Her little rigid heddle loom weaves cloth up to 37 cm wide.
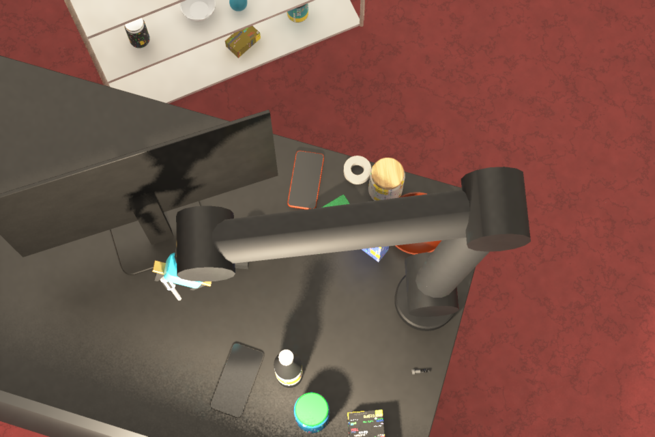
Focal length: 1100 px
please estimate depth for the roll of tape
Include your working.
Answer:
Real span ≈ 6.4 cm
Endpoints: (344, 170), (370, 170)
Apparent span = 370 − 344 = 26 px
Distance = focal length × real span ÷ apparent span = 1100 × 6.4 ÷ 26 = 270.8 cm
